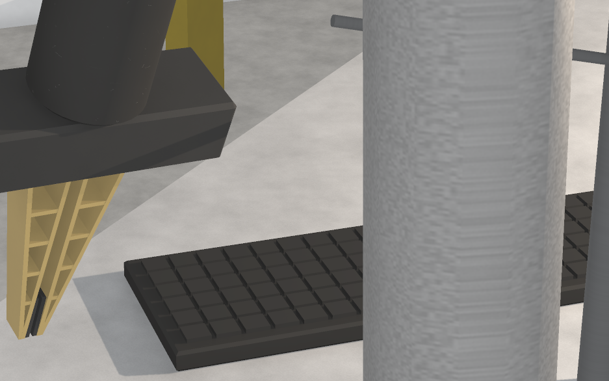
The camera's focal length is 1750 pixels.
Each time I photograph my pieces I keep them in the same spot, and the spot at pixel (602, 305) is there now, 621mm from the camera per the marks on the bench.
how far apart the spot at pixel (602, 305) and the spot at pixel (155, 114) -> 173mm
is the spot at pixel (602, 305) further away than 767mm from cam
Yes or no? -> no
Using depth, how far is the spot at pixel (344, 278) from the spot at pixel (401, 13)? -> 543mm
